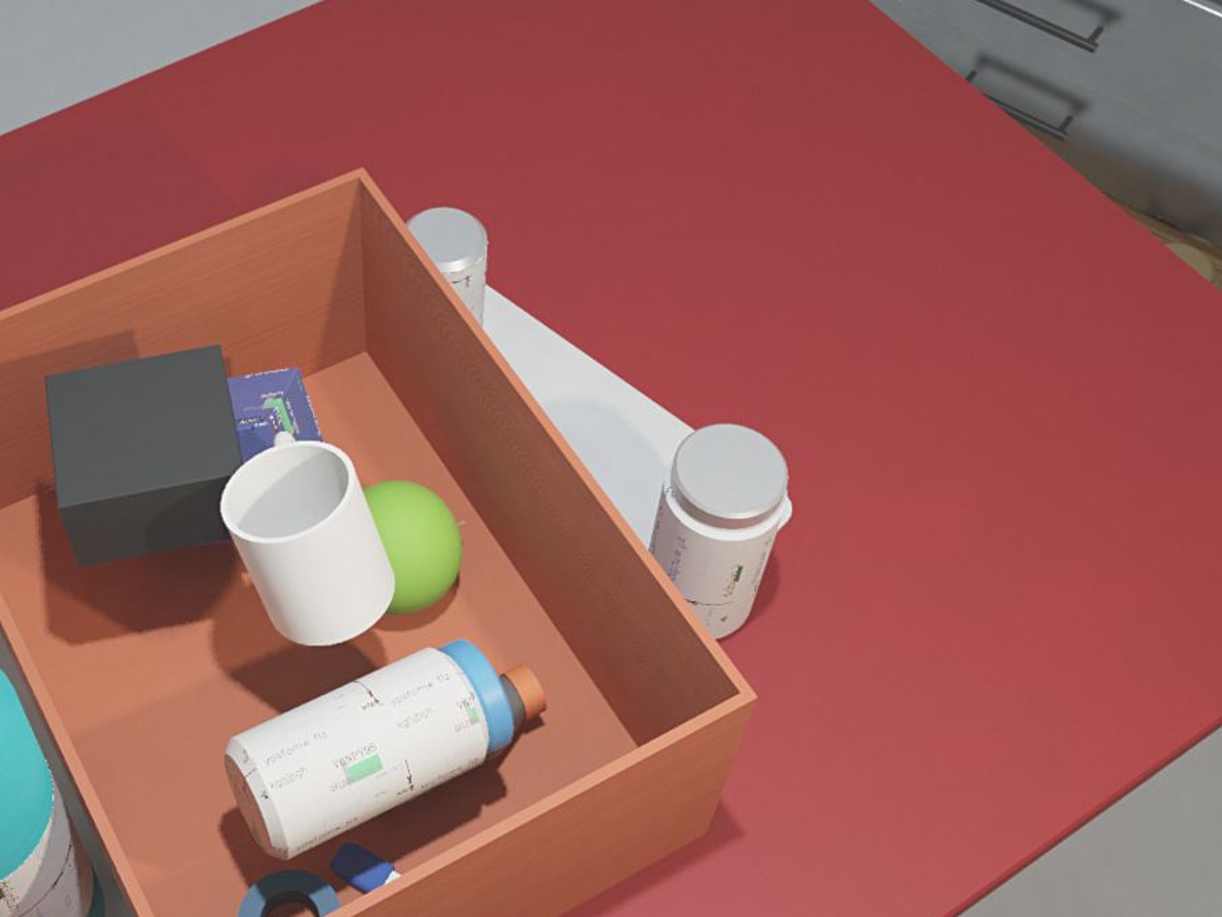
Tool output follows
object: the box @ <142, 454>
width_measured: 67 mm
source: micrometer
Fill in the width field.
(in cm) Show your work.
Physical span = 6.7 cm (given)
Answer: 6.7 cm
